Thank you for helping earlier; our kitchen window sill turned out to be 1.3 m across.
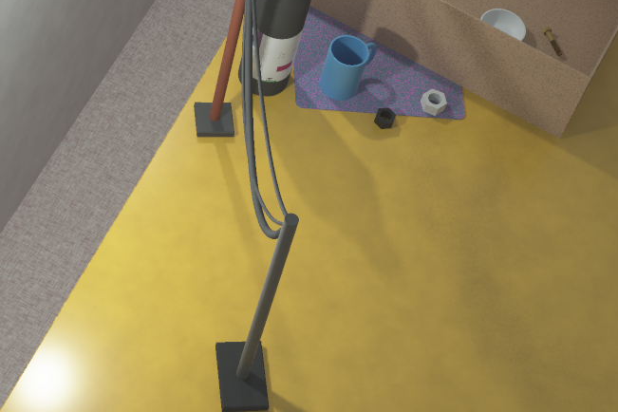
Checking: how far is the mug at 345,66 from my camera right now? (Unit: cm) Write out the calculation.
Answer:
Actual size ~ 11.1 cm
Edge pixels: (336, 99), (356, 37)
Size in the image = sqrt((356 - 336)**2 + (99 - 37)**2) = 65 px
Focal length ~ 1580 px
Distance = focal length * actual size / size in the image = 1580 * 11.1 / 65 = 269.8 cm
